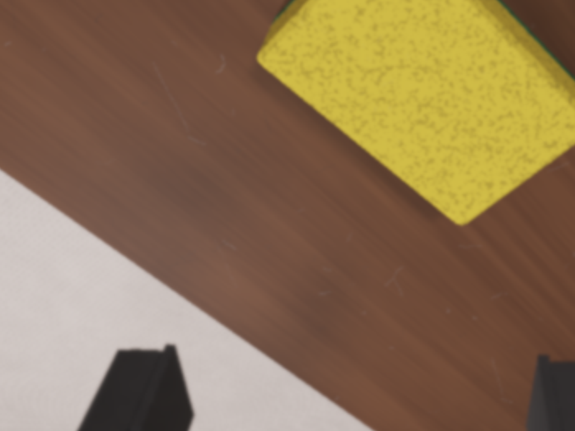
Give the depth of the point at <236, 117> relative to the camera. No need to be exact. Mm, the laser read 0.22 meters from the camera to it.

0.22 meters.

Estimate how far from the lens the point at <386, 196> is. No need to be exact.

0.23 meters.

